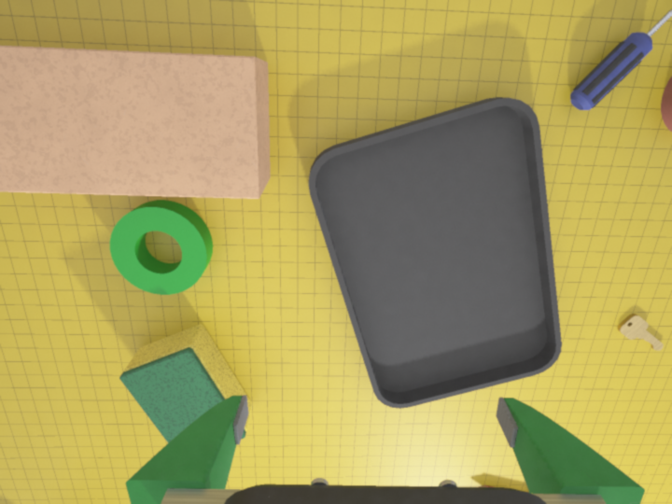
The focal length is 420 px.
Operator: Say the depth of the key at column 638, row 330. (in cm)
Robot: Approximately 34.7 centimeters.
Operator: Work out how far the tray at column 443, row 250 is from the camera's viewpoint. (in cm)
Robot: Approximately 31.4 centimeters.
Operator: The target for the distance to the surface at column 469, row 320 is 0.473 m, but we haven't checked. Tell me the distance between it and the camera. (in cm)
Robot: Approximately 33.8 centimeters.
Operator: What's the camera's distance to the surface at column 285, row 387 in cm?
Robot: Approximately 35.9 centimeters.
